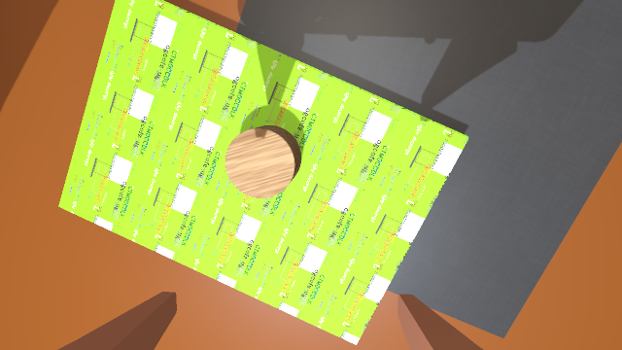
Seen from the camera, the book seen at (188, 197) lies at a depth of 26.1 centimeters.
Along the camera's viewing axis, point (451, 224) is 25.9 centimeters out.
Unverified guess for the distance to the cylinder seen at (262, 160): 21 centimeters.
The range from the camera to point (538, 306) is 26.4 centimeters.
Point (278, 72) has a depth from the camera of 23.6 centimeters.
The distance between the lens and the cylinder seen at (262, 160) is 21.9 centimeters.
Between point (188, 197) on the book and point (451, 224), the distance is 19 centimeters.
